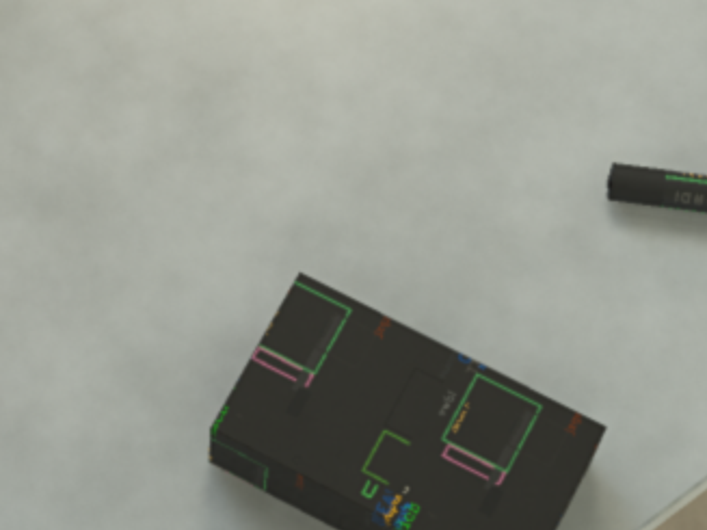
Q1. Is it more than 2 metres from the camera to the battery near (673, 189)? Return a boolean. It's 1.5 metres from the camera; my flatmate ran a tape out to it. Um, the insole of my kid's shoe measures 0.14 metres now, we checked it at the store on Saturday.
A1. false

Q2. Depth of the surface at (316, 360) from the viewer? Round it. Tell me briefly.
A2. 1.4 metres.

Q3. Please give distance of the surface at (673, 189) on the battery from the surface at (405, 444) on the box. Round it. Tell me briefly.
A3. It comes to 0.2 metres.

